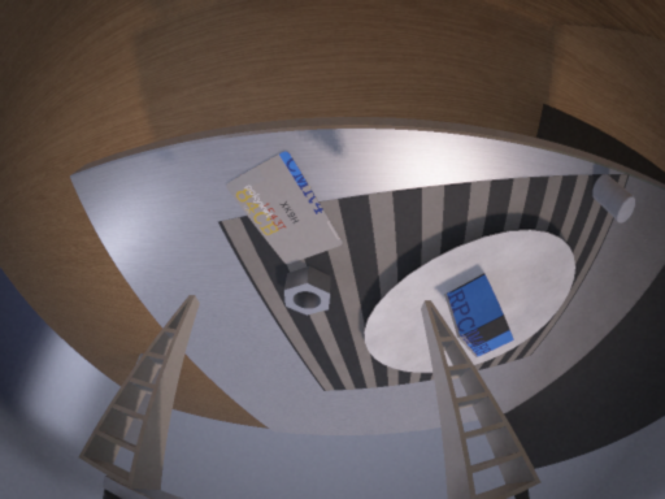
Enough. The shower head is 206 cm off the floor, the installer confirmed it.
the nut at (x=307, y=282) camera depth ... 21 cm
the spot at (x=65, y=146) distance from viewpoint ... 66 cm
